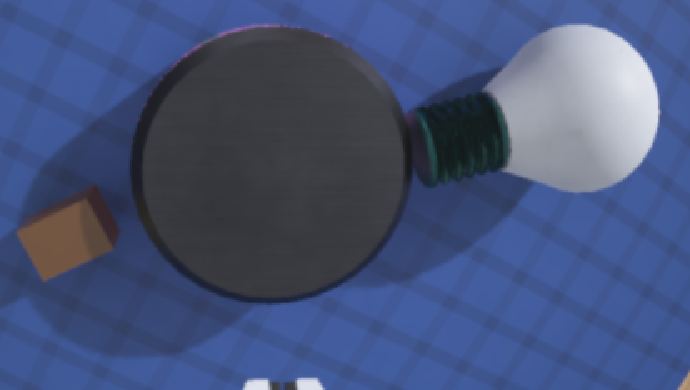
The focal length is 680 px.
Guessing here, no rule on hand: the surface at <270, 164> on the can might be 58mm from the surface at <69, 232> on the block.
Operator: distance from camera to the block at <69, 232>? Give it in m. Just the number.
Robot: 0.202
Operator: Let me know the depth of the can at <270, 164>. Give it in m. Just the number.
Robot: 0.194
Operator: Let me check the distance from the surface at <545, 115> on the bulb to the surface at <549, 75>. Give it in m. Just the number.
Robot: 0.012
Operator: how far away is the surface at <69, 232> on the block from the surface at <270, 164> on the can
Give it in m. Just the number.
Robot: 0.069
